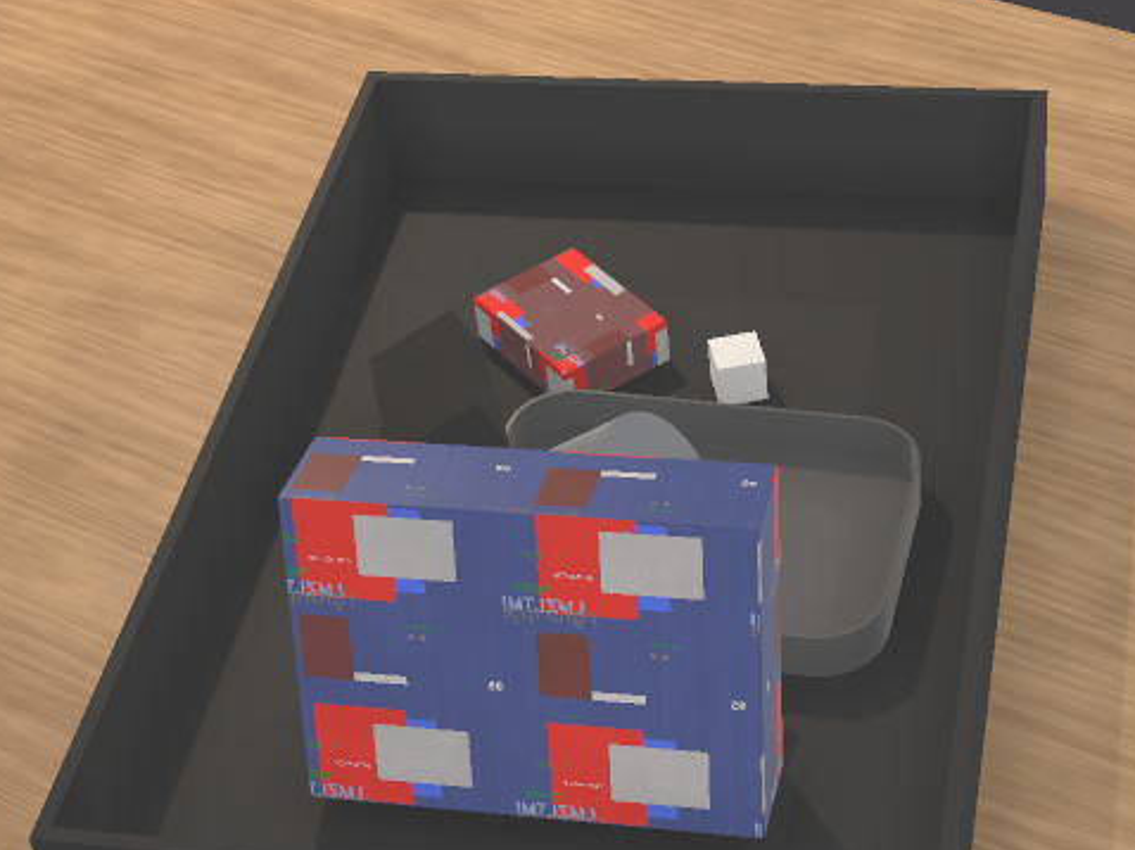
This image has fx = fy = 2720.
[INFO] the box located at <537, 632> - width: 21.9cm
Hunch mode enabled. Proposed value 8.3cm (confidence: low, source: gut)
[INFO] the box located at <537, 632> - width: 21.9cm
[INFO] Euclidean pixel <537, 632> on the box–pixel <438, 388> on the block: 26cm
